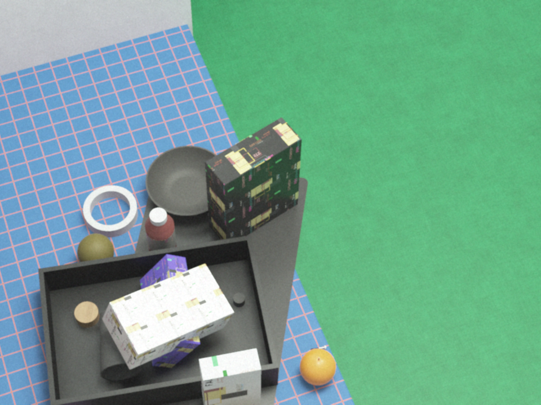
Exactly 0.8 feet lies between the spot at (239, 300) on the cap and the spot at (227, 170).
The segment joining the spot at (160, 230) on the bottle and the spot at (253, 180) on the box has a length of 0.6 feet.
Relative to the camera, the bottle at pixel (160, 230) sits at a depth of 6.5 feet.
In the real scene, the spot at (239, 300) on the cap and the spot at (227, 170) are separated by 0.8 feet, point to point.
